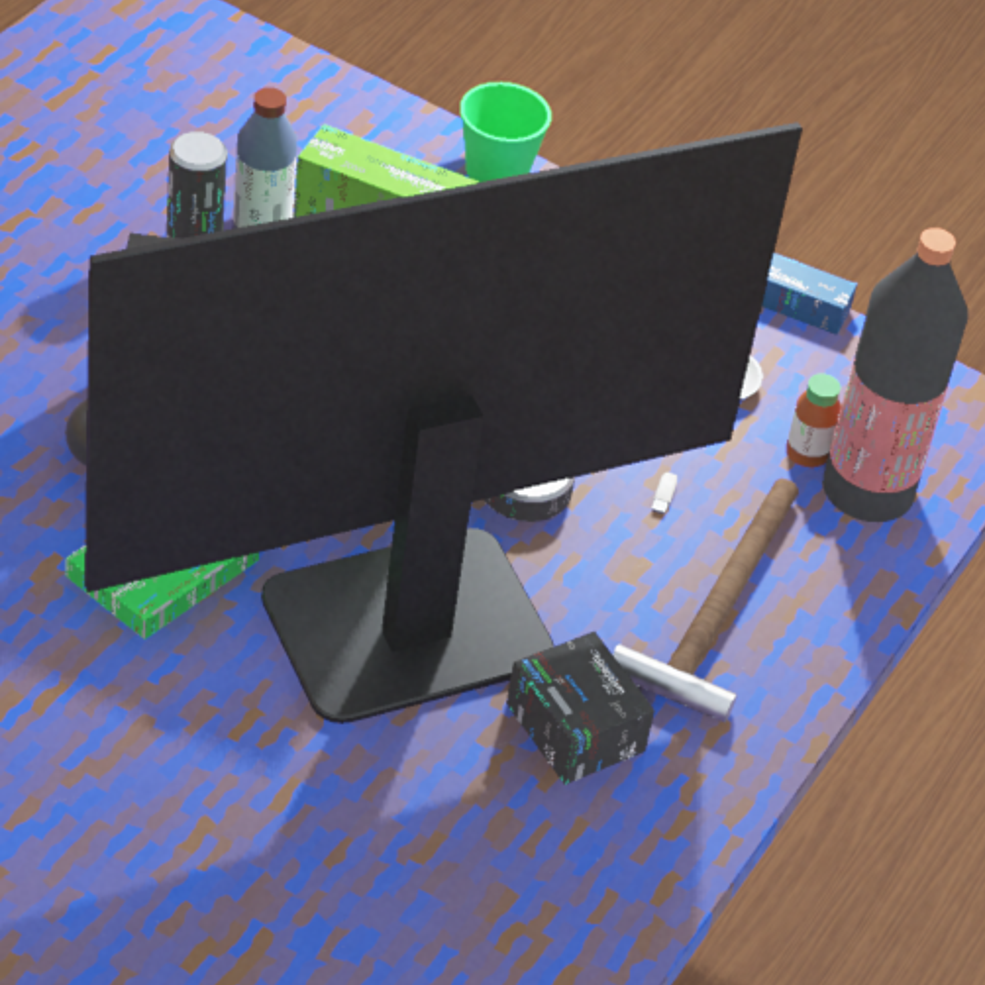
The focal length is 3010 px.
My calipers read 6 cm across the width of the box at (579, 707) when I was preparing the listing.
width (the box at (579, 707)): 6 cm
